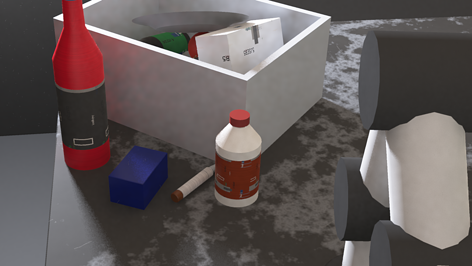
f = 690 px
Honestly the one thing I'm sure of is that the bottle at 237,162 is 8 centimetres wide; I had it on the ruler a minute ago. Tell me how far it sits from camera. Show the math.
Actual size = 8.0 cm (your figure)
Opposite edges: (215, 157), (260, 159)
Apparent size = sqrt((260 - 215)^2 + (159 - 157)^2) = 45 px
Depth = focal length * actual size / apparent size = 690 * 8.0 / 45 = 122.7 cm
